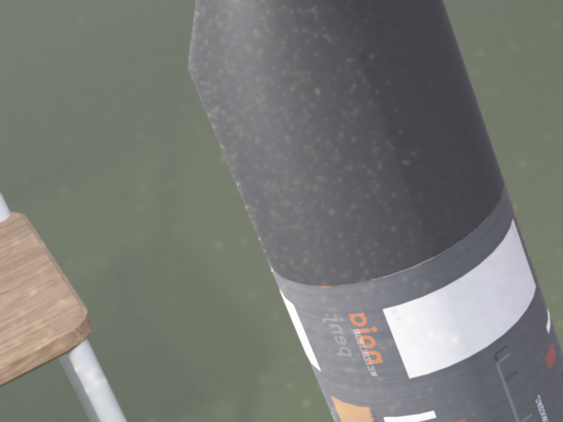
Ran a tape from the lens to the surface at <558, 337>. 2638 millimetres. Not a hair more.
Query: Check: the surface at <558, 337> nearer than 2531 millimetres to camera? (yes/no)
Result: no
